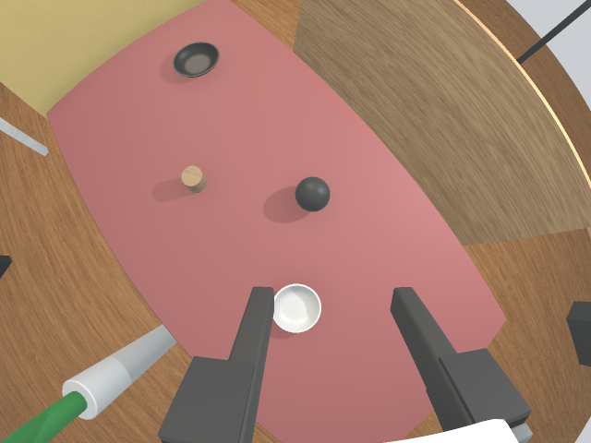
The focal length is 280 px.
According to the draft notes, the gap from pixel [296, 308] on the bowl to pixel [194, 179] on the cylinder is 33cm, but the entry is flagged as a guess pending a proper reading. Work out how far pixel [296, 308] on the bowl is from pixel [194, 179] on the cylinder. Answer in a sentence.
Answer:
A straight line from pixel [296, 308] on the bowl to pixel [194, 179] on the cylinder would be 26.2cm long.
